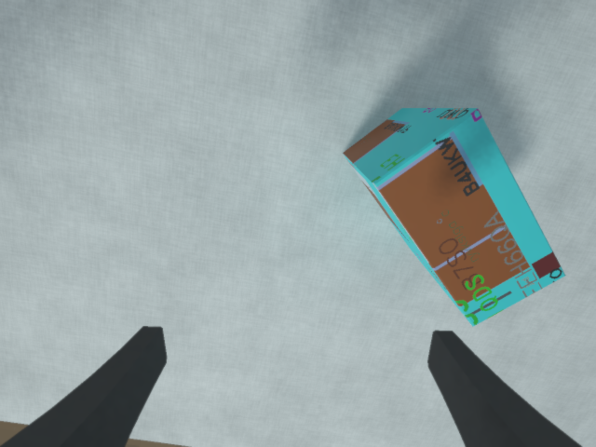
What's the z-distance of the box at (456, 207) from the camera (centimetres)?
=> 13 centimetres from the camera.
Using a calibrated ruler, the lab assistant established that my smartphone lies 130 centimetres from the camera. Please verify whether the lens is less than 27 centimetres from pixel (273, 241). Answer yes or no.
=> Yes
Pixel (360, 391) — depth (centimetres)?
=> Looks like 29 centimetres.
